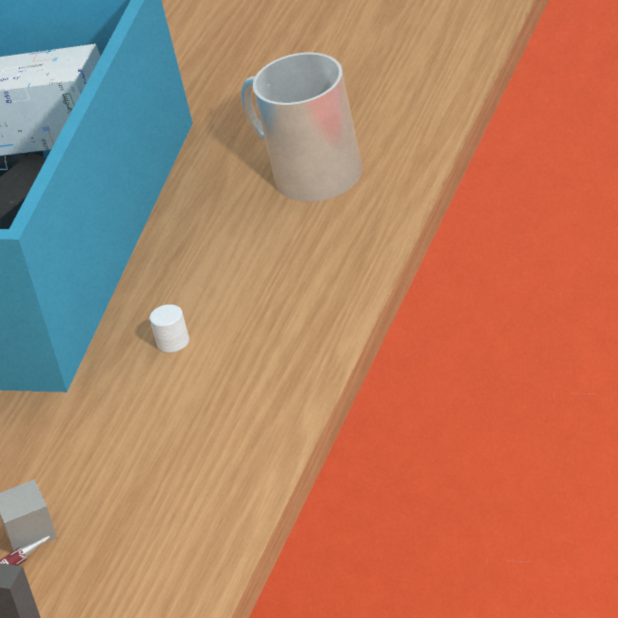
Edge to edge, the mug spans 0.09 metres.
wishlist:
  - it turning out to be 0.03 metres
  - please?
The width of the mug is 0.09 metres.
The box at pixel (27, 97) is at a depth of 2.39 metres.
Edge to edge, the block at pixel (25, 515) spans 0.04 metres.
